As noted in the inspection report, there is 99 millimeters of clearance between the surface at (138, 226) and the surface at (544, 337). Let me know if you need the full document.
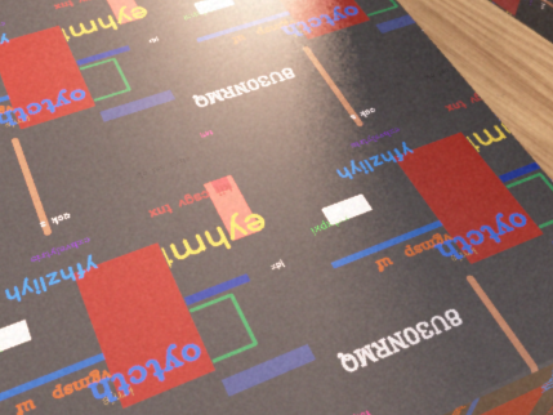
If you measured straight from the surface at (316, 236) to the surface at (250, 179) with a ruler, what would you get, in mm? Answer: around 24 millimeters
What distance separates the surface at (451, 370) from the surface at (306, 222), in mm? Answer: around 50 millimeters
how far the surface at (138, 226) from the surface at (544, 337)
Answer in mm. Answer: 99 millimeters
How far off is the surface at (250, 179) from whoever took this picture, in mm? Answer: around 213 millimeters
